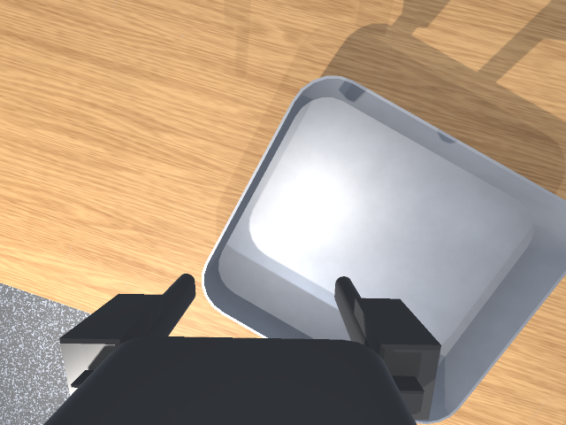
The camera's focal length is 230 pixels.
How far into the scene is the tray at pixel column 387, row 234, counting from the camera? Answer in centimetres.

23.2 cm from the camera.

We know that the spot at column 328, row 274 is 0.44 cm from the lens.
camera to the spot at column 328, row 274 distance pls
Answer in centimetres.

That 0.44 cm doesn't fit this picture. I'd estimate 24.1 cm.

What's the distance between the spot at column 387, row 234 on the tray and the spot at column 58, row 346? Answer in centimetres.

roughly 152.7 cm

